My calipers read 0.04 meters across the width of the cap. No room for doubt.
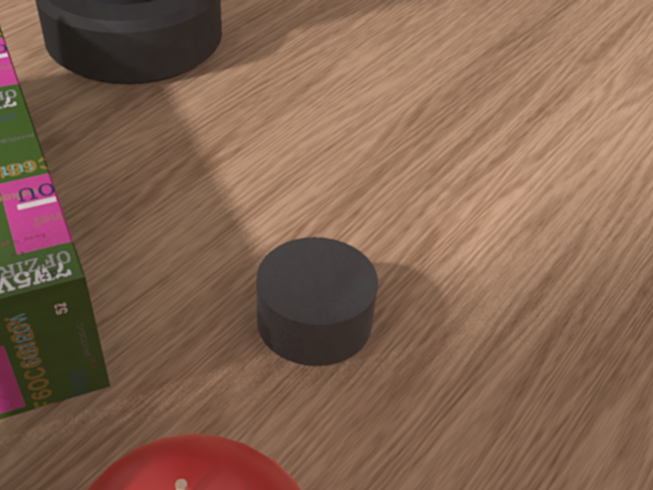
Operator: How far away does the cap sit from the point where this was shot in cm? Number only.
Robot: 27.4
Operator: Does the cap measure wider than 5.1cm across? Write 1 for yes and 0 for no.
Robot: 0
